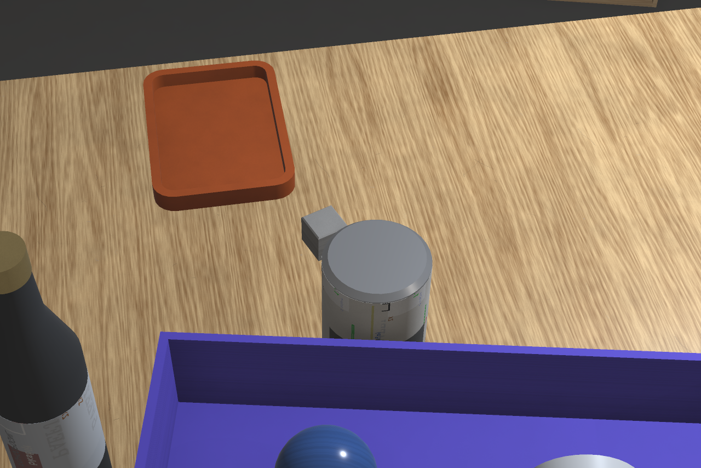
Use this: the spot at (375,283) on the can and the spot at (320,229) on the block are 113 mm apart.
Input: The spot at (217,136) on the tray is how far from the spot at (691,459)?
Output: 346 mm
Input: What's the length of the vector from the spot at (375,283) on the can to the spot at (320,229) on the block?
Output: 113 mm
